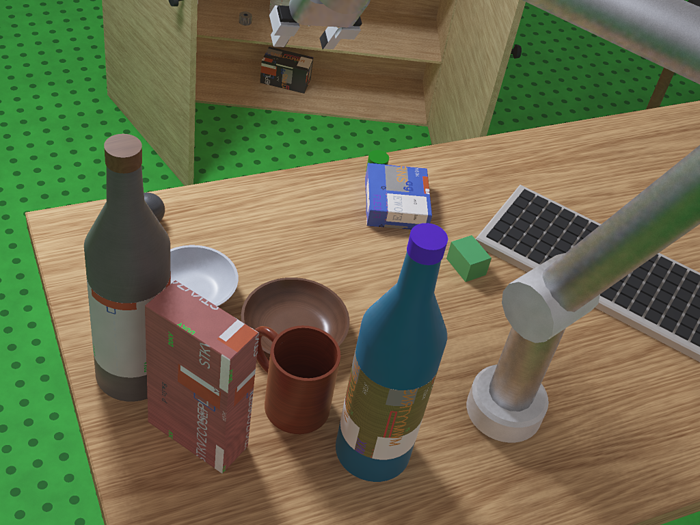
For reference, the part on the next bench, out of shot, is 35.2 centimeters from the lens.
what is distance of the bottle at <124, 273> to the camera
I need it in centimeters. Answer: 85.3
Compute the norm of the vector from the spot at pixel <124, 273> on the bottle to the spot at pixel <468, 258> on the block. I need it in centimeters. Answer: 44.8
